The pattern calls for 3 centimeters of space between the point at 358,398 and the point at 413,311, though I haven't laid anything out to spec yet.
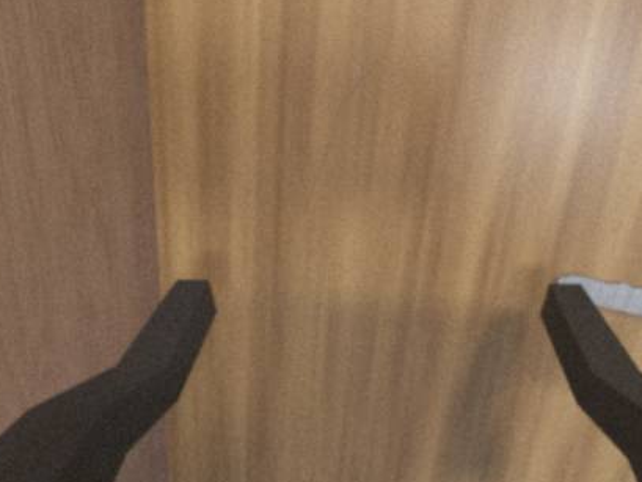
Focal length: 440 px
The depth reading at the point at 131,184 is 39.7 centimeters.
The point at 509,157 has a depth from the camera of 10.8 centimeters.
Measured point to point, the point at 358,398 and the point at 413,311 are 3.6 centimeters apart.
